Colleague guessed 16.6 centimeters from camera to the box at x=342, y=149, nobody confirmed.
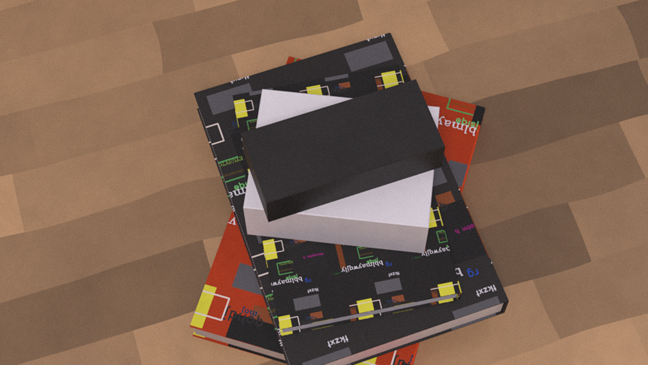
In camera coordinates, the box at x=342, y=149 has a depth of 85.5 centimeters.
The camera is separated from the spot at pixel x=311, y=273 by 90.5 centimeters.
